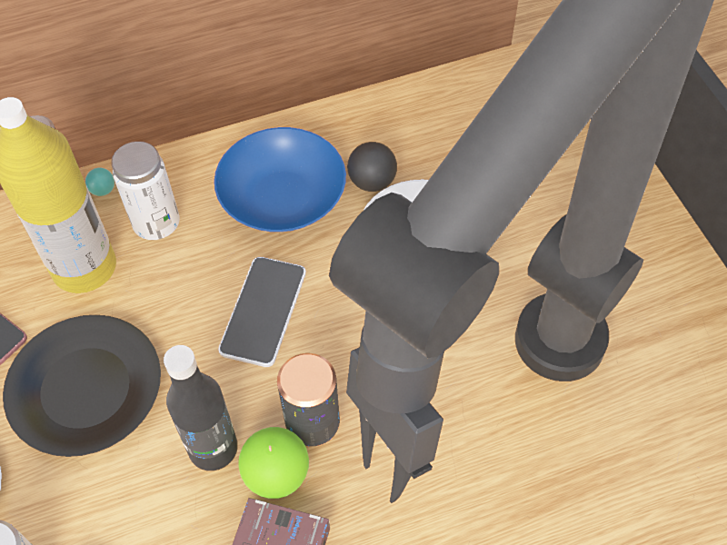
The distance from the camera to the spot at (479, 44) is 1.745 m.
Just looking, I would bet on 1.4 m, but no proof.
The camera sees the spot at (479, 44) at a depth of 1.745 m.
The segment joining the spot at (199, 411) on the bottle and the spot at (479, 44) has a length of 1.006 m.
